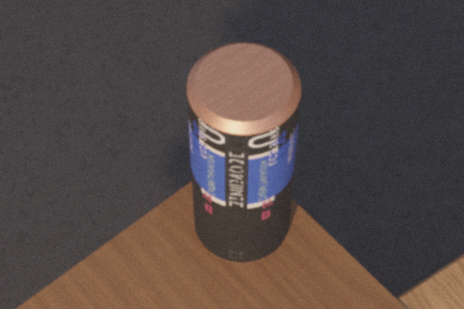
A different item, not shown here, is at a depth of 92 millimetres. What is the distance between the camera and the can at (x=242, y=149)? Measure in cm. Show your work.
Physical size ≈ 5.1 cm
Opposite edges: (190, 152), (295, 152)
Size in pixels = 295 − 190 = 105 px
Focal length ≈ 1070 px
Distance from the camera = focal length × physical size ÷ size in pixels = 1070 × 5.1 ÷ 105 = 52.0 cm
